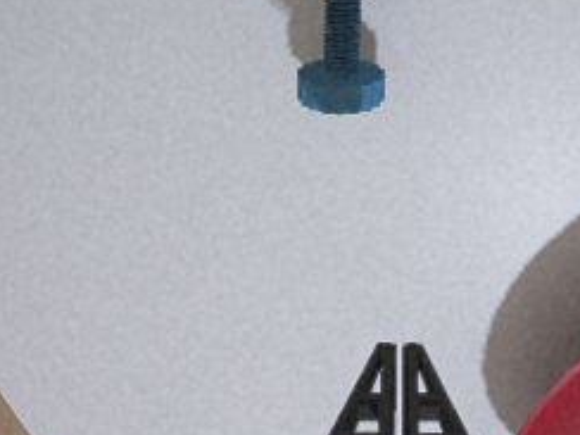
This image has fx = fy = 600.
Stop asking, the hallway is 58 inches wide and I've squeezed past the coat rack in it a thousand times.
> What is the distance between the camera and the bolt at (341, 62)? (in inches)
6 inches.
